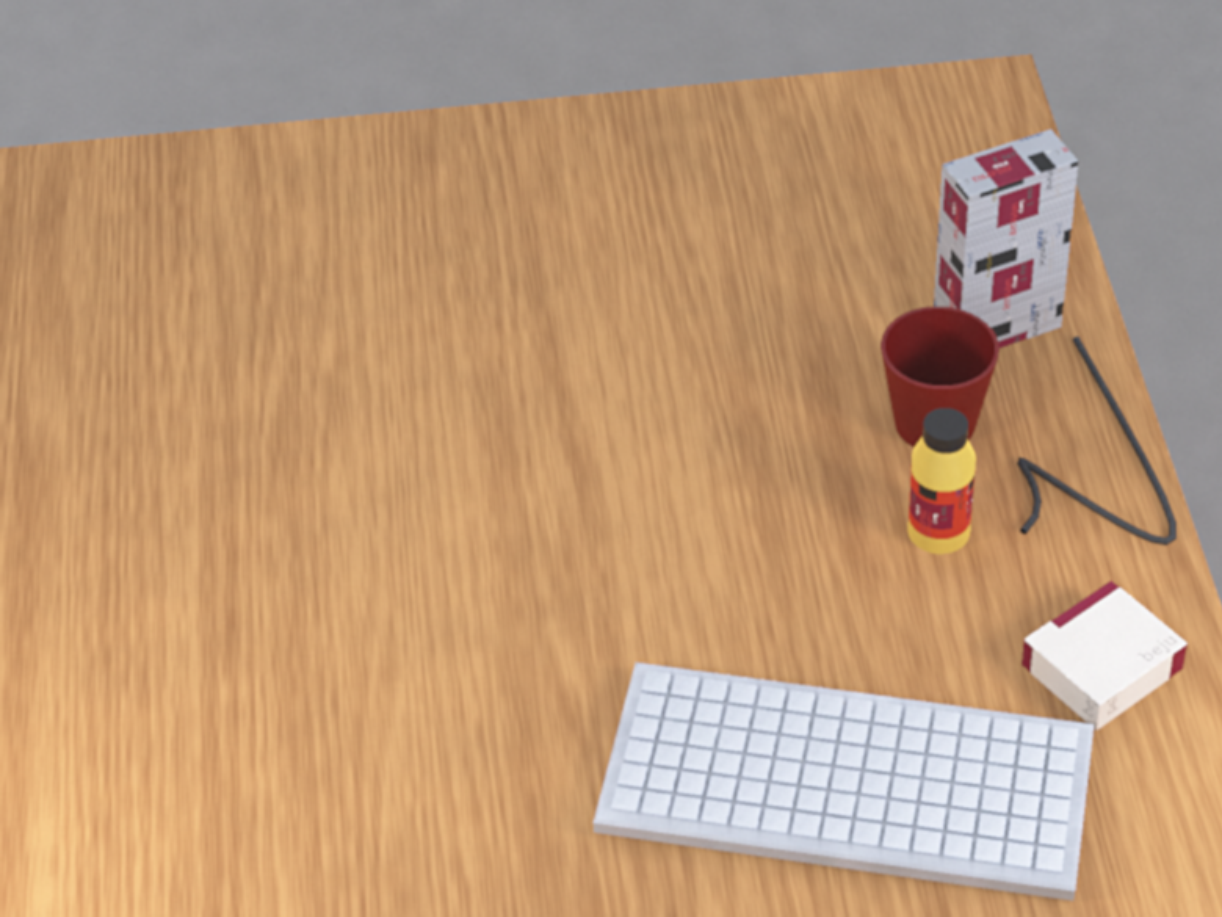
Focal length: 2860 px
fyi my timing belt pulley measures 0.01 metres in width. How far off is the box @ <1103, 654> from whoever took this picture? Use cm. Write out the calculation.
Actual size: about 8.5 cm
Endpoints: (1051, 691), (1154, 618)
Size in pixels = sqrt((1154 - 1051)^2 + (691 - 618)^2) = 126 px
Distance = focal length * actual size / size in pixels = 2860 * 8.5 / 126 = 192.9 cm
